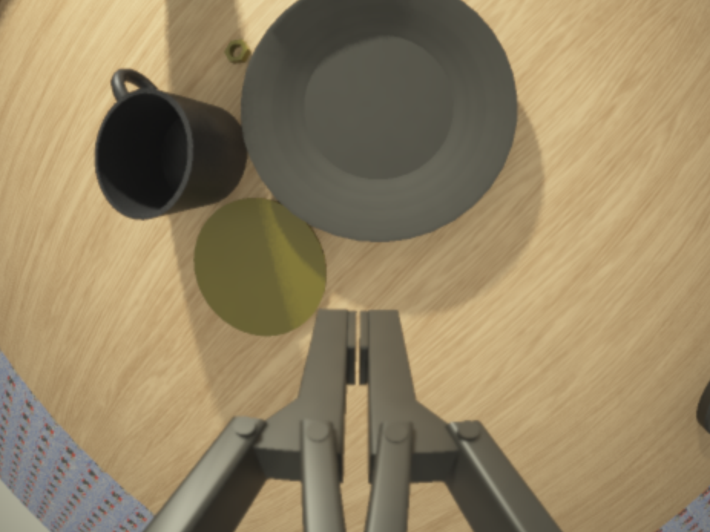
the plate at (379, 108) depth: 23.1 cm.
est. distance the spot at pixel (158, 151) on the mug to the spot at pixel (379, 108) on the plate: 16.7 cm.
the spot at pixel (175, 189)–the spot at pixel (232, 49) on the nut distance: 11.2 cm.
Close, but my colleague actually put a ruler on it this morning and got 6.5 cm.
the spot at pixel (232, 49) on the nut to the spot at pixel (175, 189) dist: 6.5 cm.
